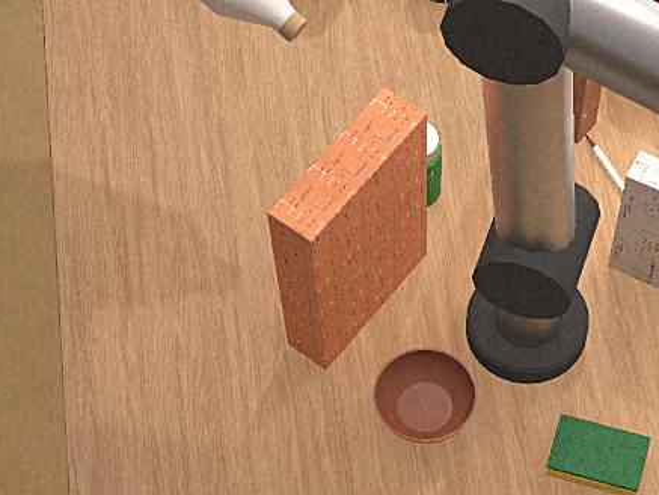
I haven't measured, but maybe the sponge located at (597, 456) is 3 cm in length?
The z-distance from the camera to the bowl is 180 cm.
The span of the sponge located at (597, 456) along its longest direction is 10 cm.
